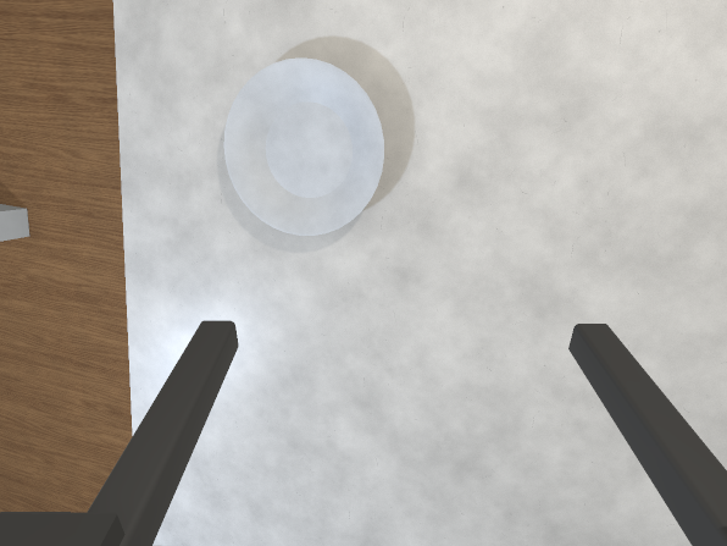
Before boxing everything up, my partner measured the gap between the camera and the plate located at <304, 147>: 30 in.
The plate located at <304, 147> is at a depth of 30 in.
